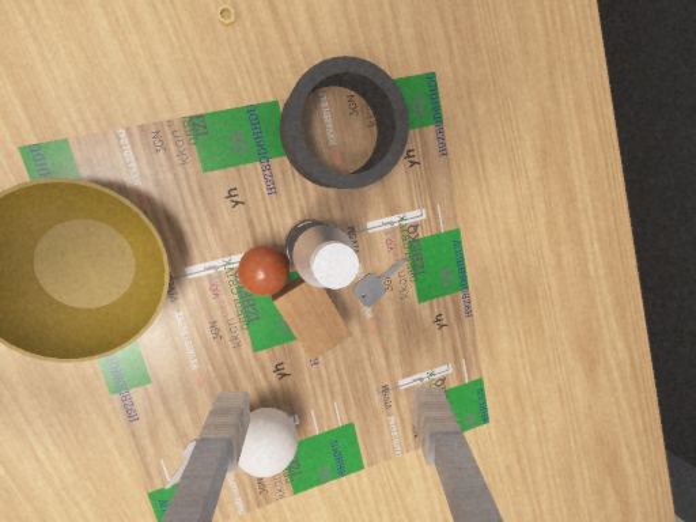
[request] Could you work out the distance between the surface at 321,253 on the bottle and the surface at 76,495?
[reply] 323 millimetres
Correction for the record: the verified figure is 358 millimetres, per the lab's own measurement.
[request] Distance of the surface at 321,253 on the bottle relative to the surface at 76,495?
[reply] 358 millimetres
